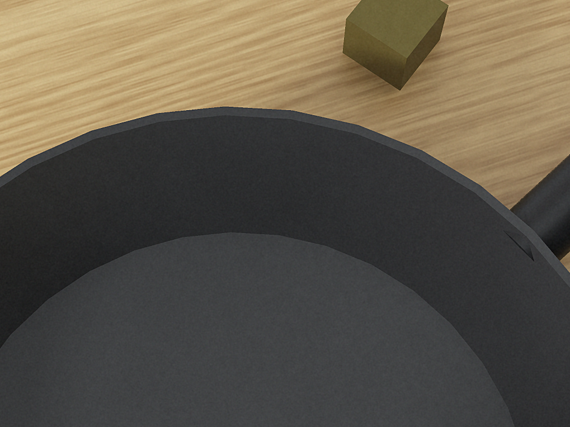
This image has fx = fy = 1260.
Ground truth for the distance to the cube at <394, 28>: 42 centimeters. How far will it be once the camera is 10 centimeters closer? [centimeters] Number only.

32

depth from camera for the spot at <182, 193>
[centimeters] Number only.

40.5

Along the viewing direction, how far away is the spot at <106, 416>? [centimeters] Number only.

39.6

